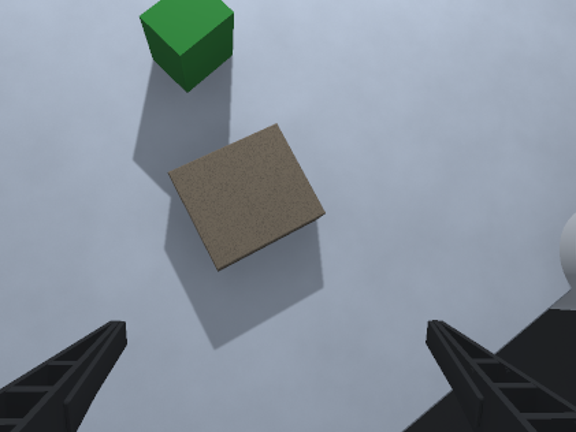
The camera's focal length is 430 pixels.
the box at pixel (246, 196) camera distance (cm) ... 28.6
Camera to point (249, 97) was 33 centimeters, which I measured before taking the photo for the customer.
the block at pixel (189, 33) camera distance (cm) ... 27.3
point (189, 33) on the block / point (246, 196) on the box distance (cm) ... 11.2
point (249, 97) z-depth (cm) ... 33
